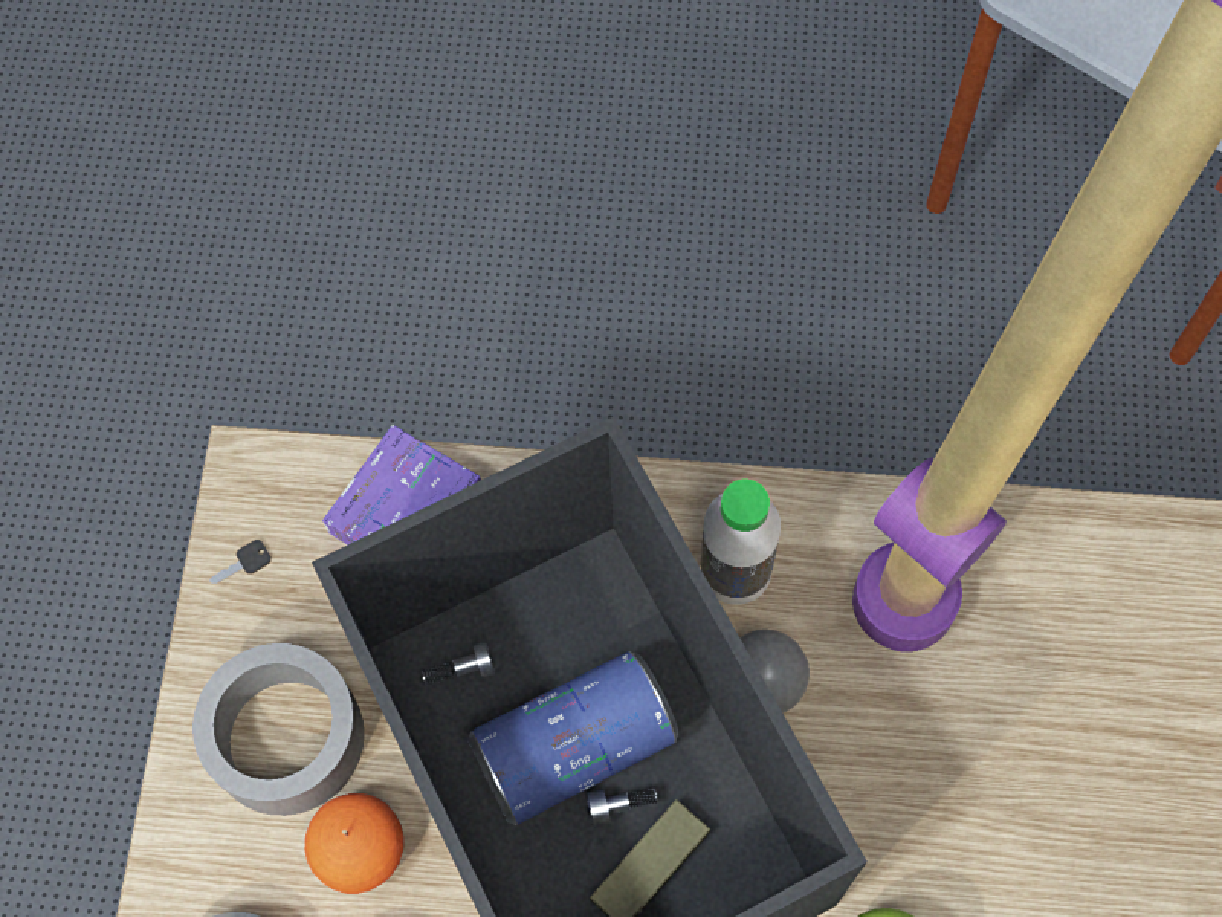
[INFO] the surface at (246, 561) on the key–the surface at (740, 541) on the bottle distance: 35 cm
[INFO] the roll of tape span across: 11 cm
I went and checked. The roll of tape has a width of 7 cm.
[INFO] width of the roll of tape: 7 cm
